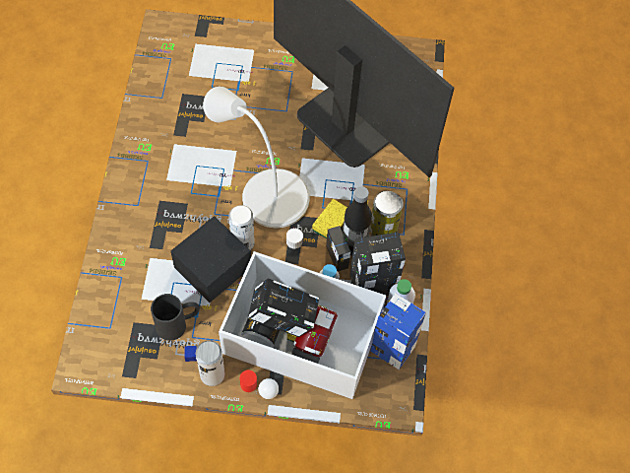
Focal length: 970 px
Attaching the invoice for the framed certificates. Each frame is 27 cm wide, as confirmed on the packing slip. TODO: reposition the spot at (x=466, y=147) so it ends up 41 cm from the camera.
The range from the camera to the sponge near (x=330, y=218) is 226 cm.
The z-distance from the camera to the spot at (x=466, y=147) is 327 cm.
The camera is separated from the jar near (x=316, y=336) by 204 cm.
